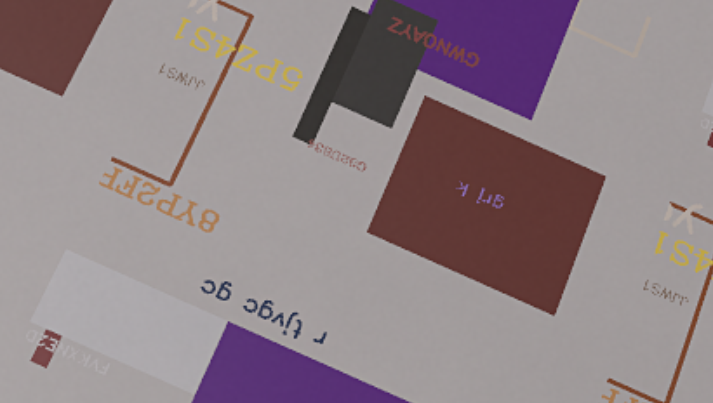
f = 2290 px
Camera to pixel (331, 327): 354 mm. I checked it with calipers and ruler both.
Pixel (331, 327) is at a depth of 354 mm.
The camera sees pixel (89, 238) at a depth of 352 mm.
